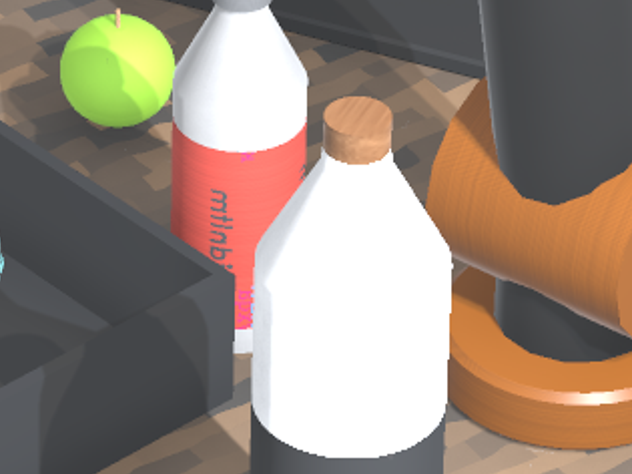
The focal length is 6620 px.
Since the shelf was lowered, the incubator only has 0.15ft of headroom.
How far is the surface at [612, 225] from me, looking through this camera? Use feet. 10.3ft.
